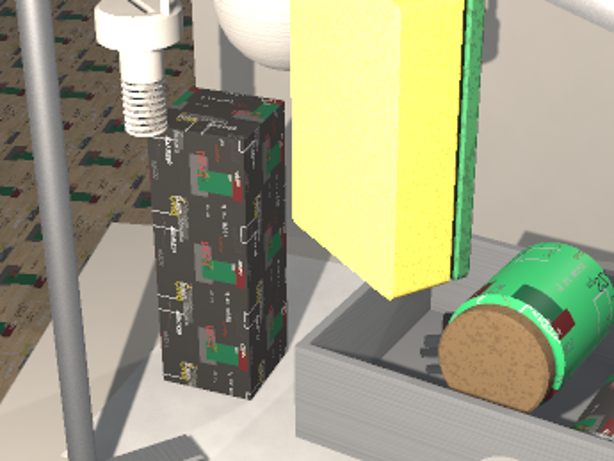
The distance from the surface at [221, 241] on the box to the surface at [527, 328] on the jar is 214 mm.
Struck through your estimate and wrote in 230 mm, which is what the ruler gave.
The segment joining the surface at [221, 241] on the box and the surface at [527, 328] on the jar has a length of 230 mm.
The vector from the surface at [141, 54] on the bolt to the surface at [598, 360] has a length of 598 mm.
